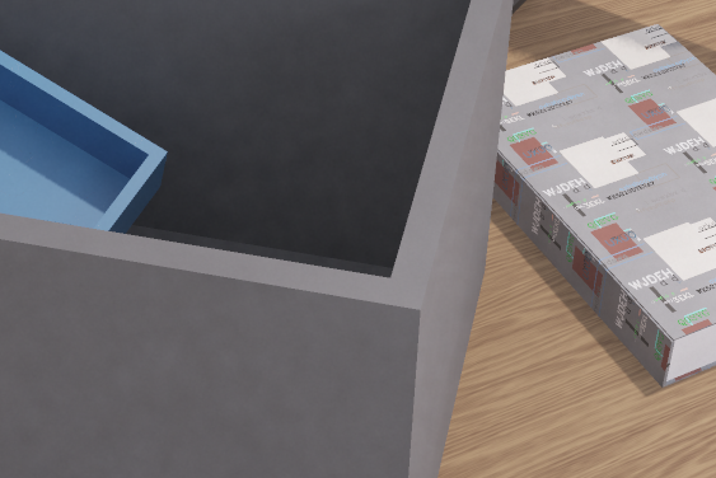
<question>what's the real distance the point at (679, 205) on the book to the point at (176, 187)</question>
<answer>0.278 m.</answer>
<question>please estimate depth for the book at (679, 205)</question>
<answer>0.943 m.</answer>
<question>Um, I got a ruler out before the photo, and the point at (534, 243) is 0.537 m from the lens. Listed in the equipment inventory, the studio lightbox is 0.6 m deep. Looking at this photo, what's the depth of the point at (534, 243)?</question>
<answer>0.537 m.</answer>
